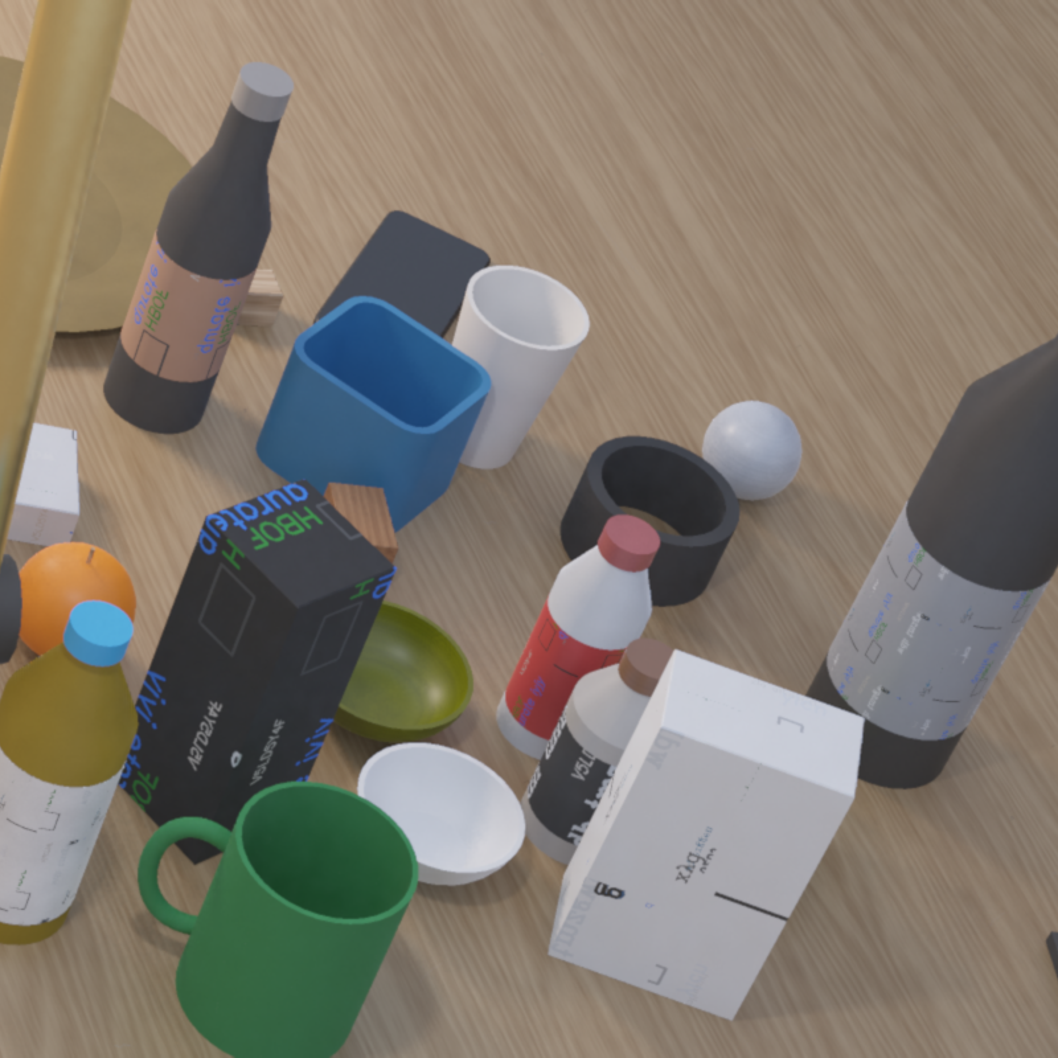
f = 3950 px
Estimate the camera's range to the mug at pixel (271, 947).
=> 1.86 m
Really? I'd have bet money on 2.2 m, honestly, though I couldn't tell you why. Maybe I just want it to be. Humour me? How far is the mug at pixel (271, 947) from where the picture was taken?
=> 1.86 m
